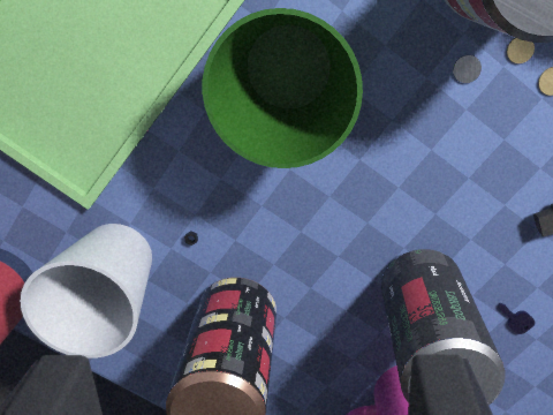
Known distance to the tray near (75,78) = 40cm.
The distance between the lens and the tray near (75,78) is 40cm.
